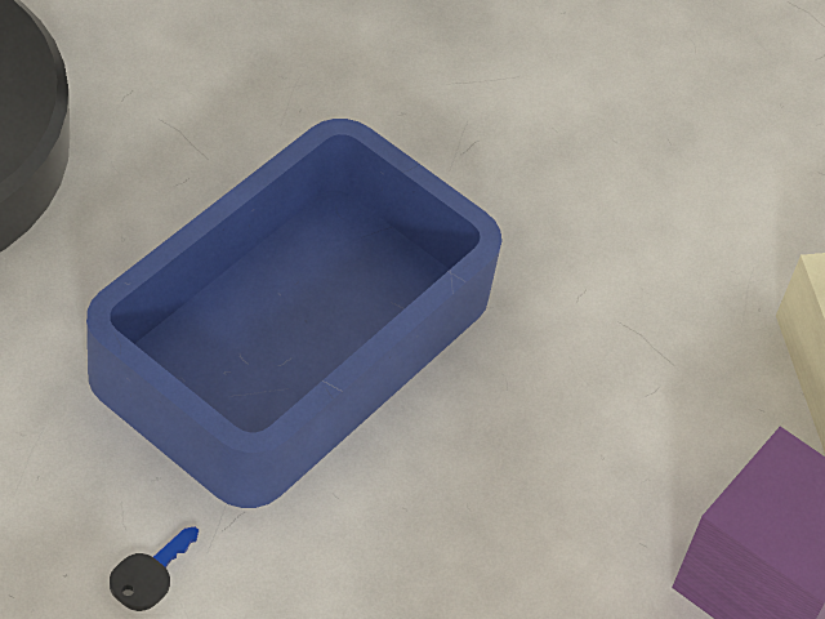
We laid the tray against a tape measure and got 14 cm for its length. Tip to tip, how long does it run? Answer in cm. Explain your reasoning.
Actual size ≈ 14.0 cm, as given
There's nothing to calculate: the length is 14.0 cm.
